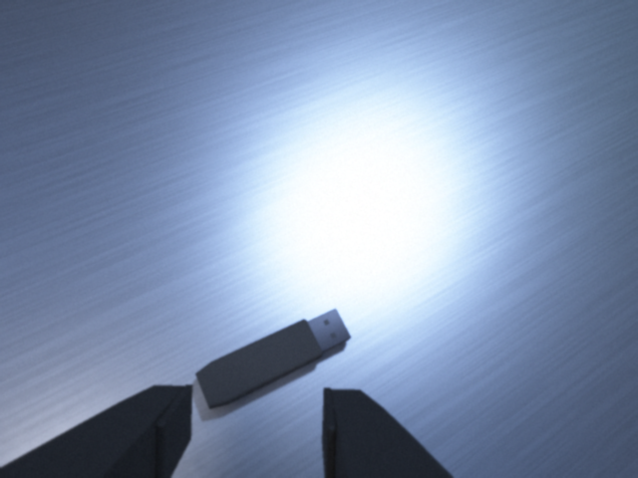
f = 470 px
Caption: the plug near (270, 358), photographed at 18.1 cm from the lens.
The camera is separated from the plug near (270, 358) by 18.1 cm.
